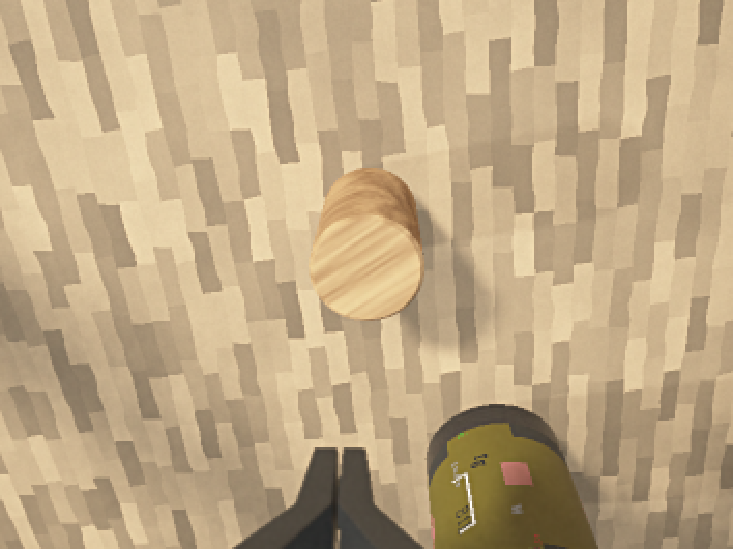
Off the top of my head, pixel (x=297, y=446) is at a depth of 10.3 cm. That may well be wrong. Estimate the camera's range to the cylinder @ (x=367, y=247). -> 21.6 cm.
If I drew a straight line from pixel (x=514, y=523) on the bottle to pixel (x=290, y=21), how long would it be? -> 20.1 cm.
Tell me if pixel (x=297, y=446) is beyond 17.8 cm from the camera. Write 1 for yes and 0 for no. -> 1
